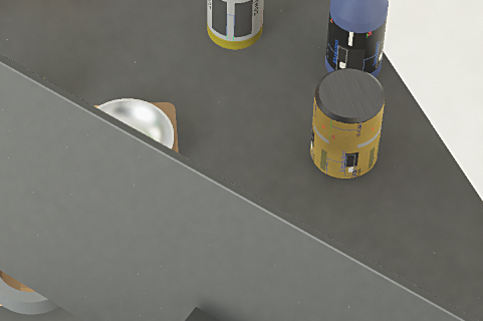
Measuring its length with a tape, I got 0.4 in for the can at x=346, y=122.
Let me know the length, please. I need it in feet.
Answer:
About 0.4 feet, going by the photo. Is 0.4 in a typo?
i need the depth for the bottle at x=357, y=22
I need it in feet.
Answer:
6.9 feet.
